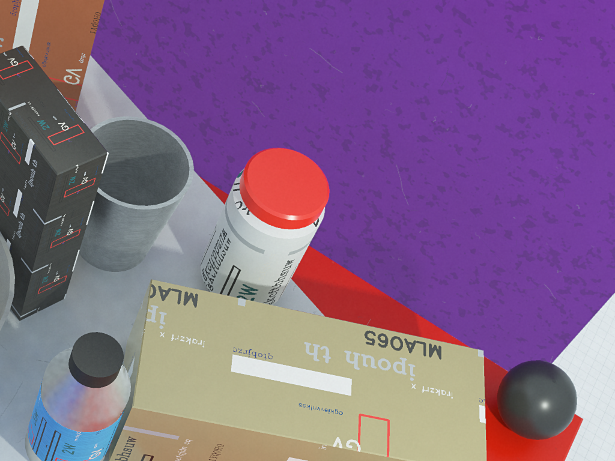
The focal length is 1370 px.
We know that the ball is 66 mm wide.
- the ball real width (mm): 66
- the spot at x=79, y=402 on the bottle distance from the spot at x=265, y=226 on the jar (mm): 215
